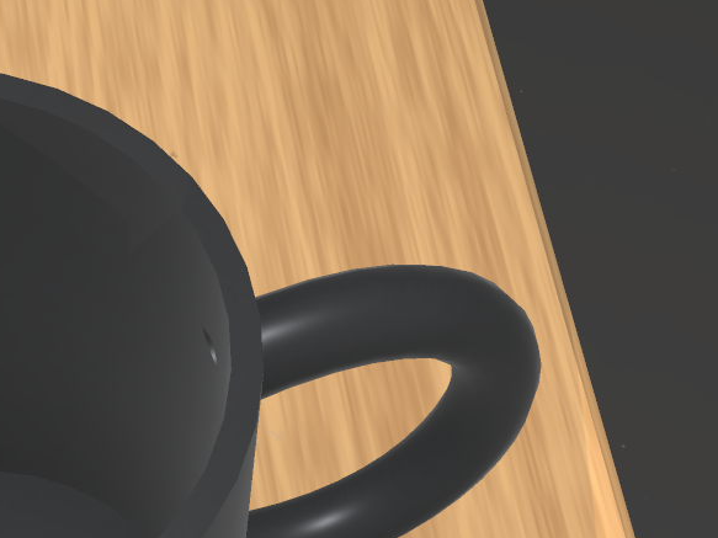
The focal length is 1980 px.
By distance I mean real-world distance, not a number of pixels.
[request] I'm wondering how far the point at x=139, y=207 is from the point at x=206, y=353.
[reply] In the real scene, the point at x=206, y=353 and the point at x=139, y=207 are separated by 1.7 cm, point to point.
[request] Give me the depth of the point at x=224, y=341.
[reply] The camera depth at the point at x=224, y=341 is 19 cm.
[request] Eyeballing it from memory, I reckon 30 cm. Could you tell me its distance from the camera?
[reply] The camera is separated from the point at x=224, y=341 by 19 cm.
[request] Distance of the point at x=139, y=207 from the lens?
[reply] The range from the camera to the point at x=139, y=207 is 19.9 cm.
